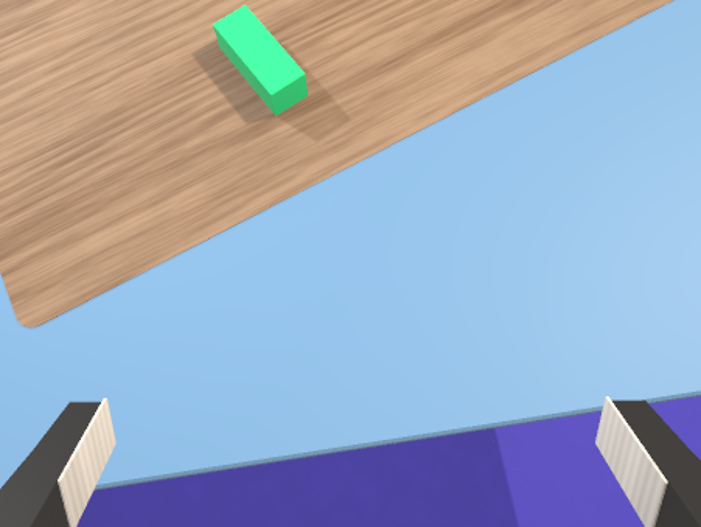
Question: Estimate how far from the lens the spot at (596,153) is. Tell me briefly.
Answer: Estimated at 40 centimeters.

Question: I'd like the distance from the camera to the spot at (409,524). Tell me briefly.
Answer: Maybe 108.4 centimeters.

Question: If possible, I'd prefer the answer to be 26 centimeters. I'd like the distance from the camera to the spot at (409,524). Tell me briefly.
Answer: About 108.4 centimeters.

